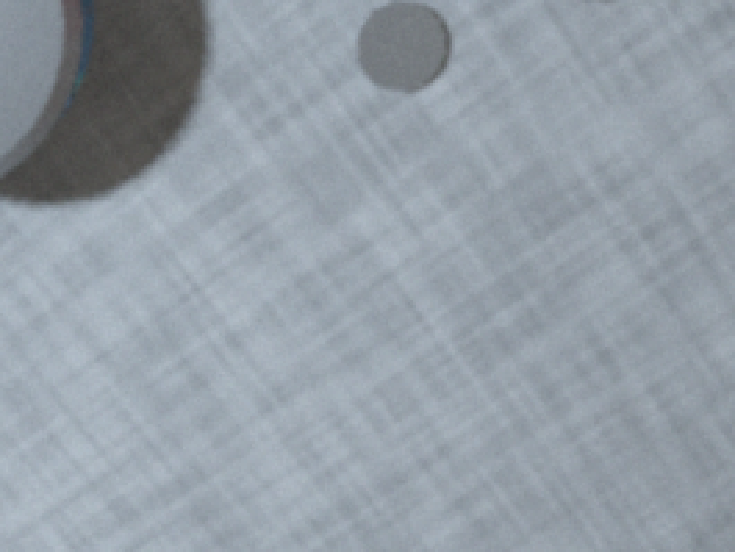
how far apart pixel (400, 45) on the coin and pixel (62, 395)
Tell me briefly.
About 13.2 centimetres.
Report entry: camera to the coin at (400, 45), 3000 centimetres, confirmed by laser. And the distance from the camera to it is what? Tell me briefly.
About 33.5 centimetres, going by the photo. Is 3000 centimetres a typo?
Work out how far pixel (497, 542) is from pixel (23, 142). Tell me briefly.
18 centimetres
